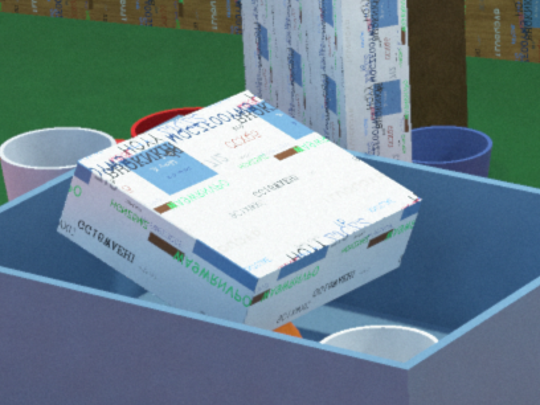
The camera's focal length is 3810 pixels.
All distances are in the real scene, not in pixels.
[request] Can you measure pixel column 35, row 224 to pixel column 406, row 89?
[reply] 0.29 meters.
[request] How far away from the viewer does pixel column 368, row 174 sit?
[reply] 2.63 meters.
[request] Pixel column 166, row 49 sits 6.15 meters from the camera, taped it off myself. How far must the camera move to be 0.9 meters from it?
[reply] 5.25 meters.
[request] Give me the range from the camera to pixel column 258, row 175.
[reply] 2.76 meters.
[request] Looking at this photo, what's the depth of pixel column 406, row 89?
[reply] 2.91 meters.
